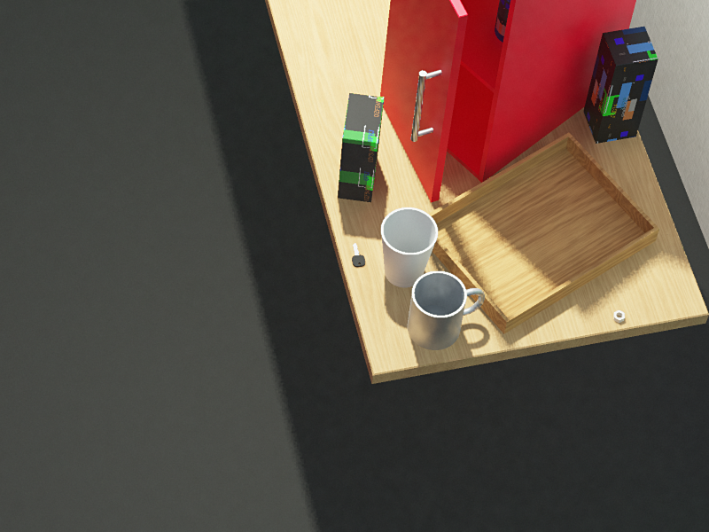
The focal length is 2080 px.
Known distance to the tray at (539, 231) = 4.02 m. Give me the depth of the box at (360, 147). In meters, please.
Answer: 3.89 m
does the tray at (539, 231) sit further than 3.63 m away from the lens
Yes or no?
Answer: yes
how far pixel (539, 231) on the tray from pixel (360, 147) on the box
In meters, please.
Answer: 0.4 m
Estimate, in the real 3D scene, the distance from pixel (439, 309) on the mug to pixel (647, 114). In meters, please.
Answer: 1.6 m
